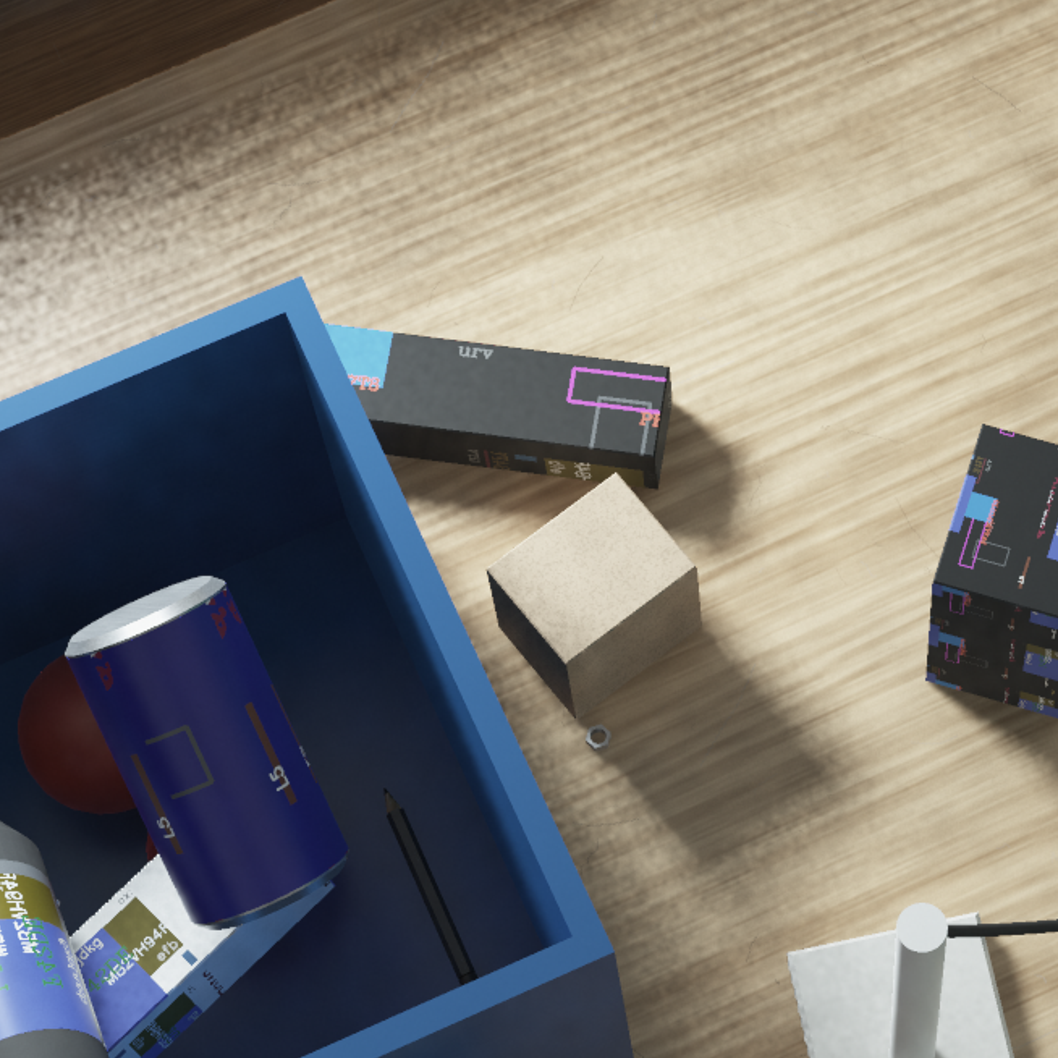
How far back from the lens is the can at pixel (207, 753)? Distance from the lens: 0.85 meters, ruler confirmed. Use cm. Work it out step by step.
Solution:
Distance ≈ 85.0 cm (given)
No estimate is needed, so the answer is 85.0 cm.
